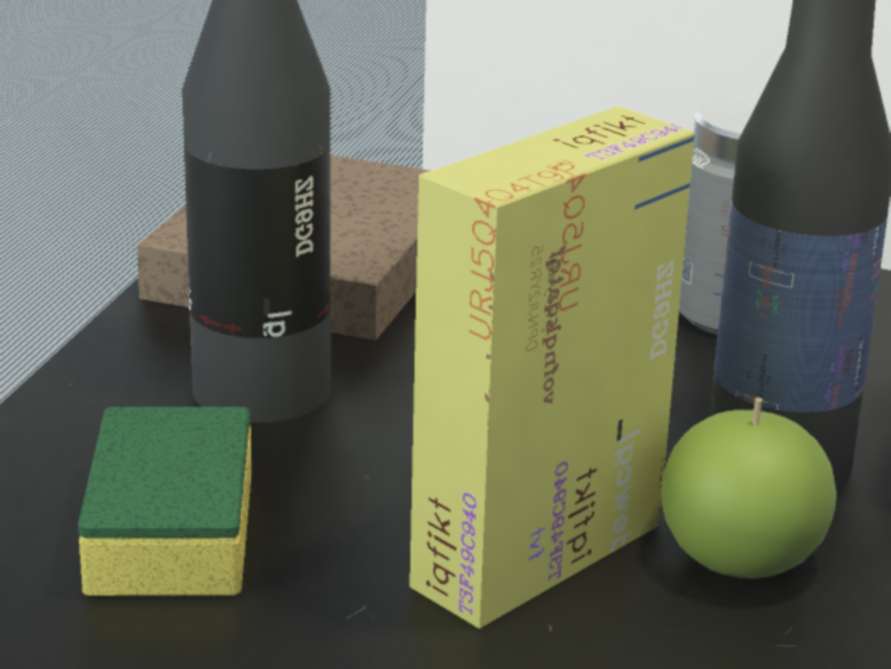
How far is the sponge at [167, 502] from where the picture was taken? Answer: 703 millimeters
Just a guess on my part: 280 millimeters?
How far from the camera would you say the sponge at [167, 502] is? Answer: 703 millimeters
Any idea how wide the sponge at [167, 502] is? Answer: 60 millimeters
